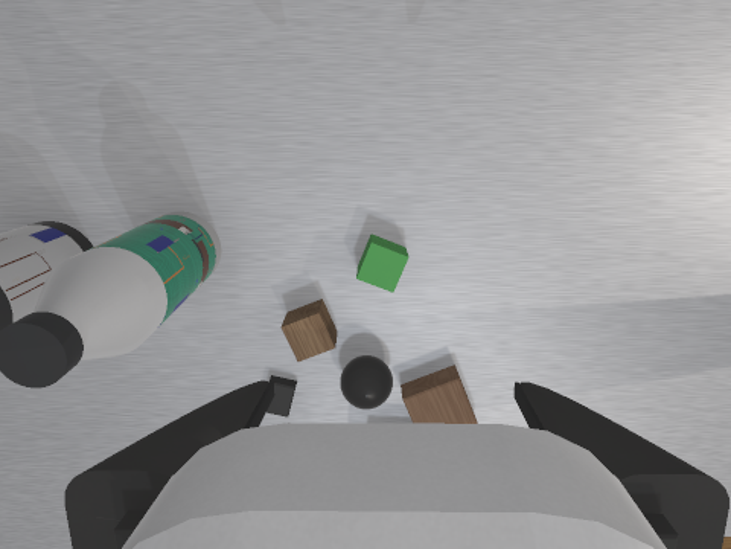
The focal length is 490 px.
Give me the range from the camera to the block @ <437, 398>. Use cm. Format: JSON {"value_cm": 40.1}
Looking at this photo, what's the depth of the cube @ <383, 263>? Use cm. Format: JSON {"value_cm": 36.2}
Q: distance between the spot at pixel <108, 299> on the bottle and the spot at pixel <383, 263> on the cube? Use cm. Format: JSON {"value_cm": 18.1}
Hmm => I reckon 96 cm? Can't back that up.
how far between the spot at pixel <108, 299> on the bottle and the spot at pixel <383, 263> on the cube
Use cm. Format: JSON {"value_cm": 18.1}
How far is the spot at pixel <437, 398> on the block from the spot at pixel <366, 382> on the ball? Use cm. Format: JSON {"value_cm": 6.5}
